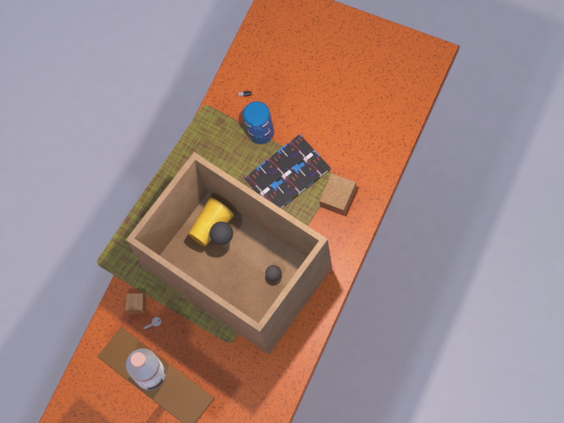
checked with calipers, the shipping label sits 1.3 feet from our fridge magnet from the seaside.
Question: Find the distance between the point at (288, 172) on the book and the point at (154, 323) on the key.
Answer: My estimate is 1.6 feet.

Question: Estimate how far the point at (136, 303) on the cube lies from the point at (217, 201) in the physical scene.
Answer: Straight line: 1 foot.

